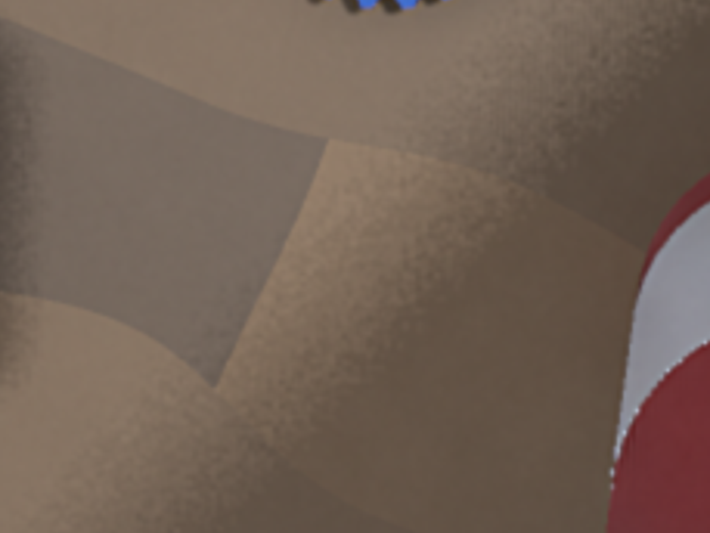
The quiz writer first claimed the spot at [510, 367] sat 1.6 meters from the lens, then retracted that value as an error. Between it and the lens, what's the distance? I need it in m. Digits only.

0.278

